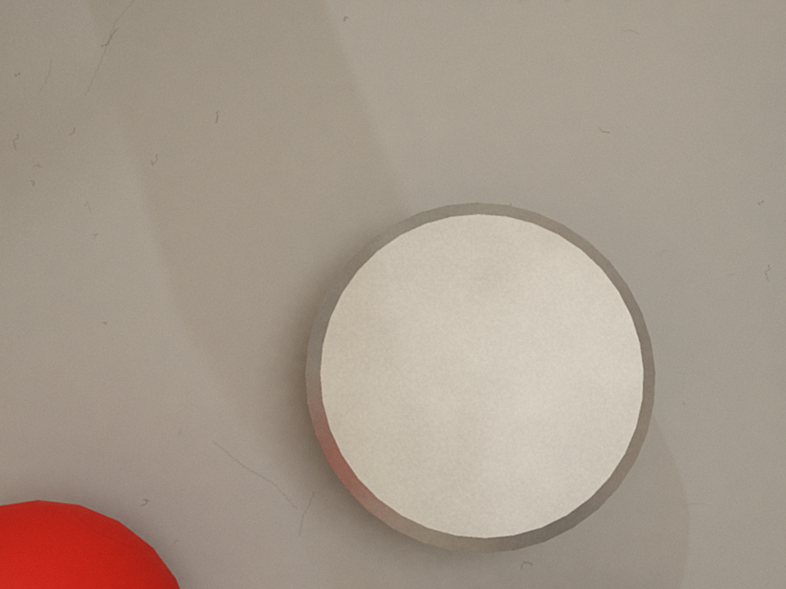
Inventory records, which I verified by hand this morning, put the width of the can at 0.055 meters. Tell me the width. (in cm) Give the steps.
Real size ≈ 5.5 cm (as stated)
No estimate is needed, so the answer is 5.5 cm.
